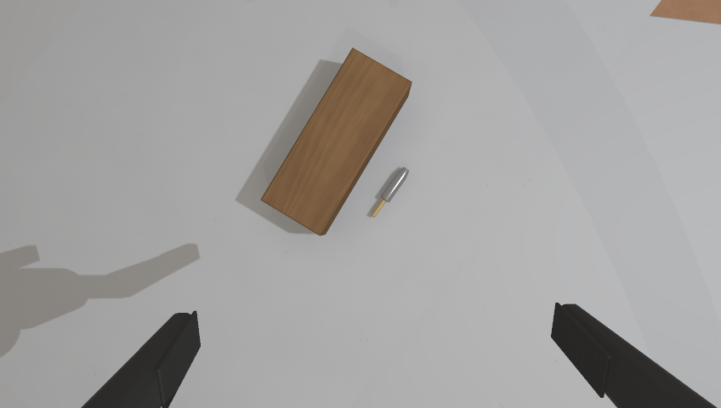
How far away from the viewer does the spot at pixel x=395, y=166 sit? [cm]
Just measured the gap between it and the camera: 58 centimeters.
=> 58 centimeters
